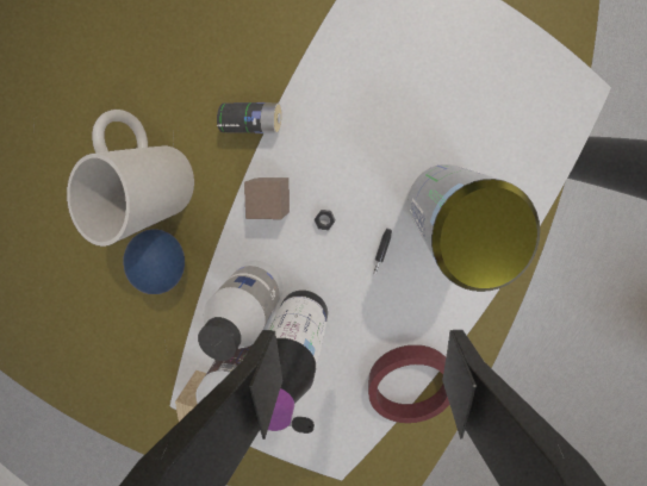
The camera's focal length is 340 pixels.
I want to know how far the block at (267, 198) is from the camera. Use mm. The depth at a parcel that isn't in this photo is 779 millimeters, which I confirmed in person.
274
